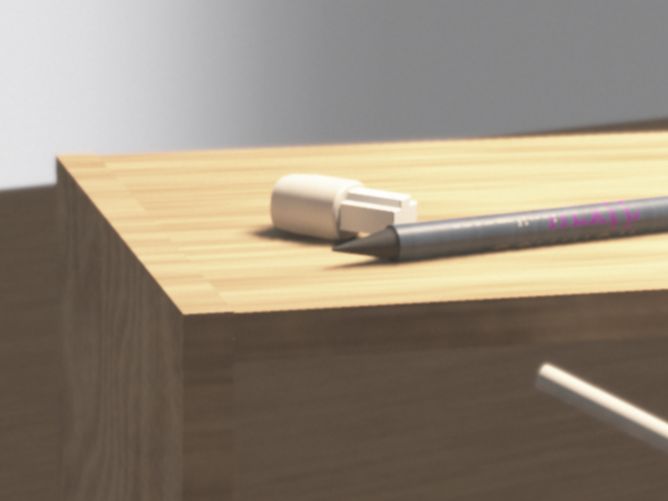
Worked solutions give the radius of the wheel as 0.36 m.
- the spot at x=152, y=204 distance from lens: 0.64 m
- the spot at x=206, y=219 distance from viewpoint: 0.63 m
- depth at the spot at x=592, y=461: 3.79 m
